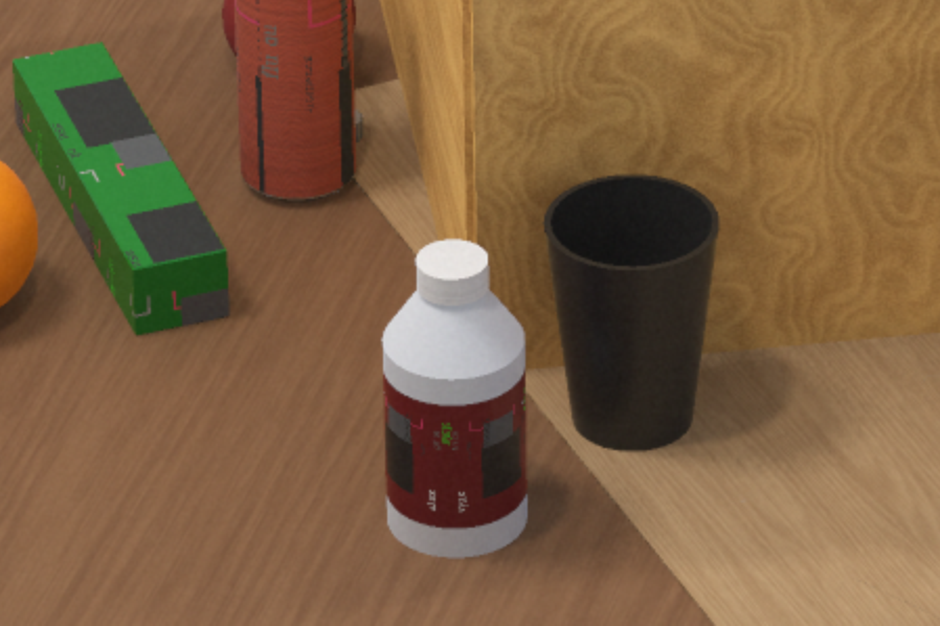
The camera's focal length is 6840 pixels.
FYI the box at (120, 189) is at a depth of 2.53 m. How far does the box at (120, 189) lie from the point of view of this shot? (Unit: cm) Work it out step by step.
Distance from the camera ≈ 253.0 cm (as stated)
So the depth is 253.0 cm.
